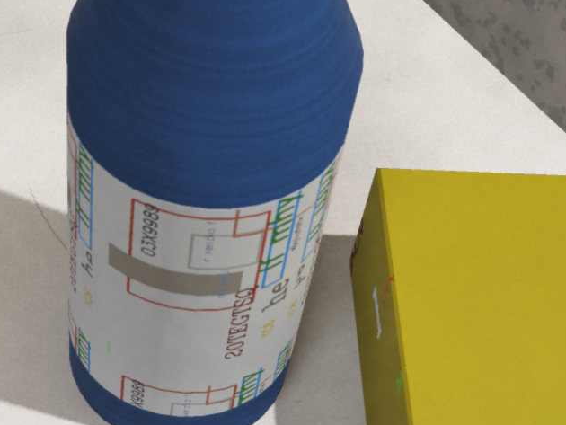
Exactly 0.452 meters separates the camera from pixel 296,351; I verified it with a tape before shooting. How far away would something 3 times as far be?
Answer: 1.356 meters
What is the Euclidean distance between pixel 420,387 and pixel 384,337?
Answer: 0.033 meters
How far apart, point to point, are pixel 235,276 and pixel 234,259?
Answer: 0.008 meters
